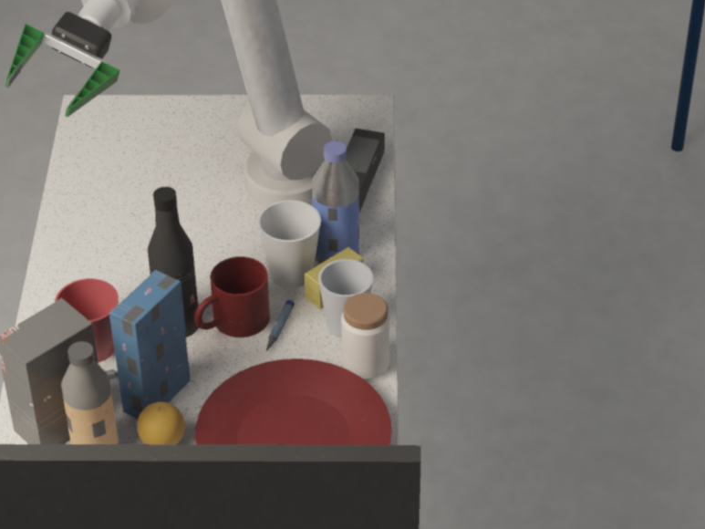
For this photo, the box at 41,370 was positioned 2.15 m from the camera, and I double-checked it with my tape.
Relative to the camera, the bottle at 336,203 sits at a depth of 2.41 m.
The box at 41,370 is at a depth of 2.15 m.
